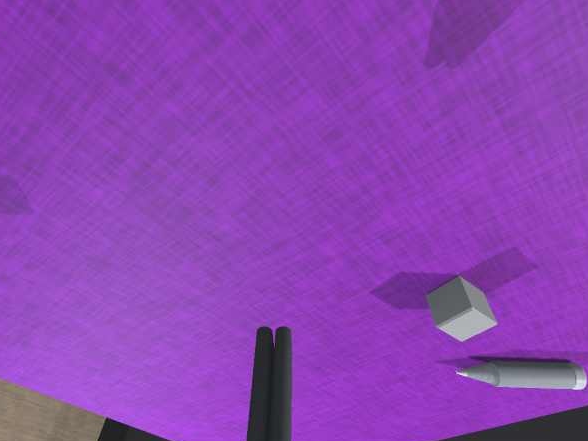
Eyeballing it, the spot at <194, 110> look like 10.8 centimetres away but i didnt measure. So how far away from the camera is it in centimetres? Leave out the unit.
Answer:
15.3
